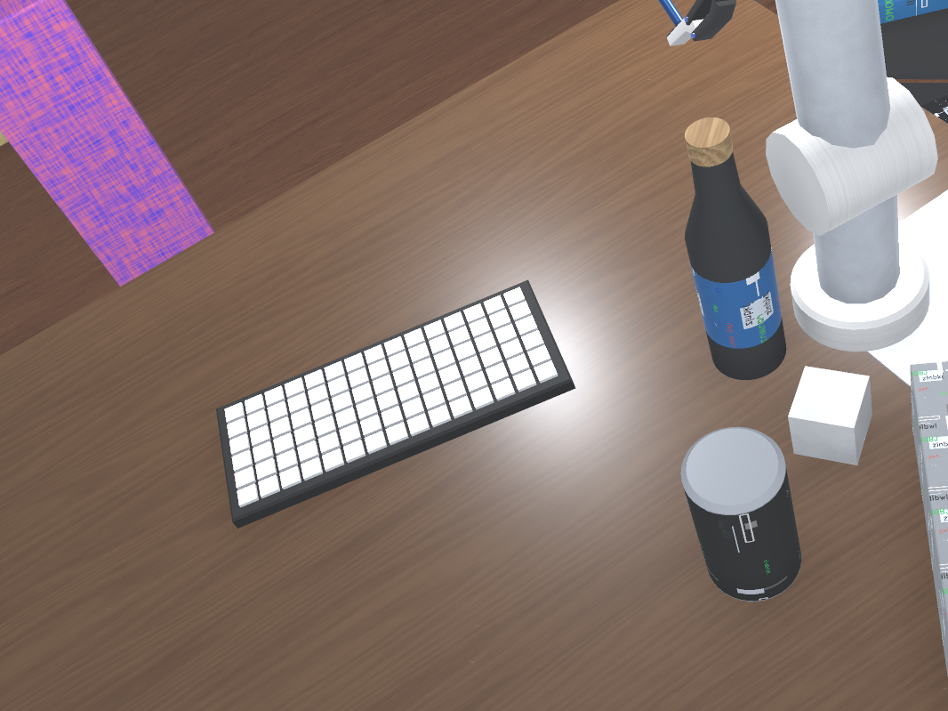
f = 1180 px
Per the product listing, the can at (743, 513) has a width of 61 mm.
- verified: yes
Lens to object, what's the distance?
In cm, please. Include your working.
Actual size = 6.1 cm (your figure)
Opposite edges: (695, 528), (791, 500)
Size in the image = √((791 - 695)² + (528 - 500)²) = 100 px
Depth = focal length × actual size / size in the image = 1180 × 6.1 / 100 = 72.0 cm
